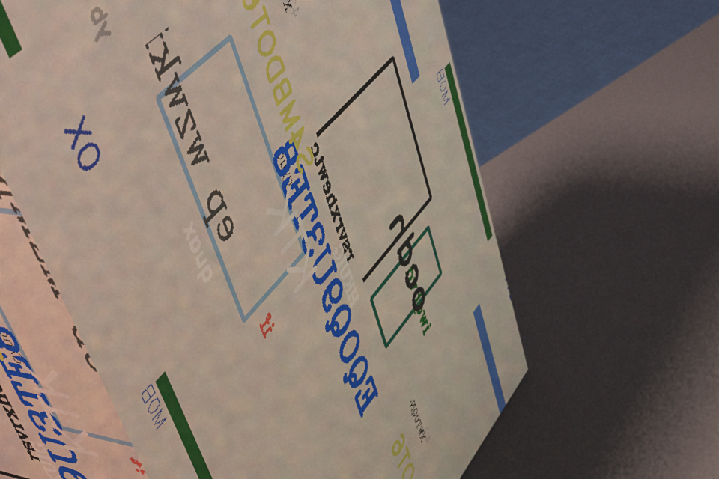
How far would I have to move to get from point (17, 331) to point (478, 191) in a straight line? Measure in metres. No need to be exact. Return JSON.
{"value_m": 0.17}
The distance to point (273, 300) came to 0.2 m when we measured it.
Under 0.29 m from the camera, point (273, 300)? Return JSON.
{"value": true}
